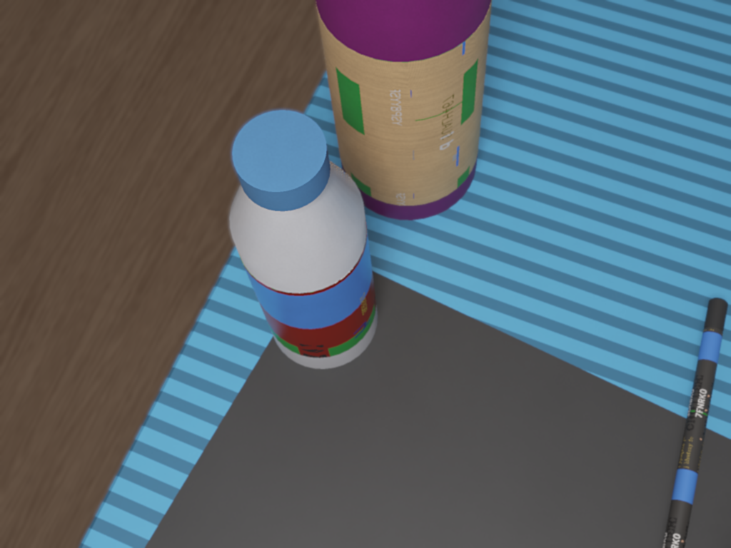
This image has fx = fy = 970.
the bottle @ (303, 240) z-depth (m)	0.325
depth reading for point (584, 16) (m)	0.498
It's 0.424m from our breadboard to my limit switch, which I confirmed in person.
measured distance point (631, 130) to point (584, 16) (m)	0.072
